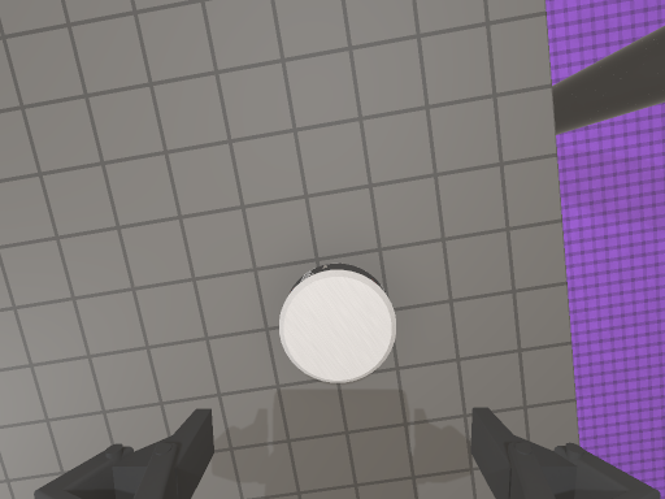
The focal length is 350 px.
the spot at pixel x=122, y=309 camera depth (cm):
28.8
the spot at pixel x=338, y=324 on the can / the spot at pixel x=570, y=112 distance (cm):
58.1
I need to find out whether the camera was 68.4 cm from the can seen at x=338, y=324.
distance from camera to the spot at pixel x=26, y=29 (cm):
26
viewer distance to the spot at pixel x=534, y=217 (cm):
27.4
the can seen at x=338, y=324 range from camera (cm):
25.1
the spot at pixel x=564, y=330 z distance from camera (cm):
28.6
